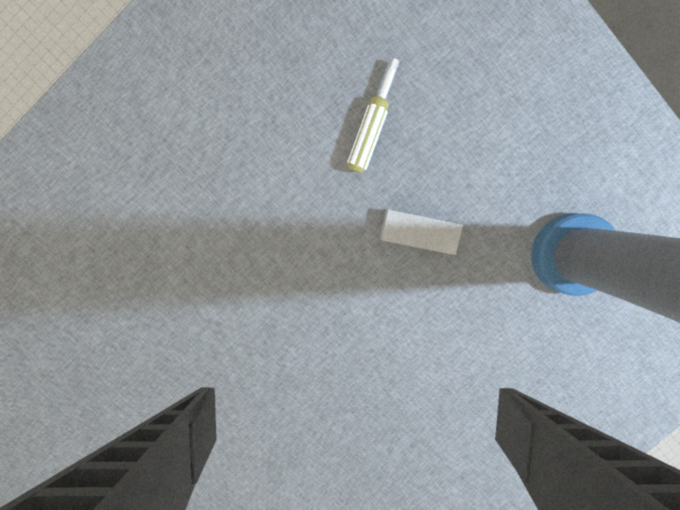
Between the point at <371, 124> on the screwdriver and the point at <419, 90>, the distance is 68 mm.
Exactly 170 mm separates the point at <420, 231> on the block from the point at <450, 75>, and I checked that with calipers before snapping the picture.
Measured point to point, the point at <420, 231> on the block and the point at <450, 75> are 170 mm apart.
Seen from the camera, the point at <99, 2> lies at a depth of 1088 mm.
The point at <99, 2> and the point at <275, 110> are 1079 mm apart.
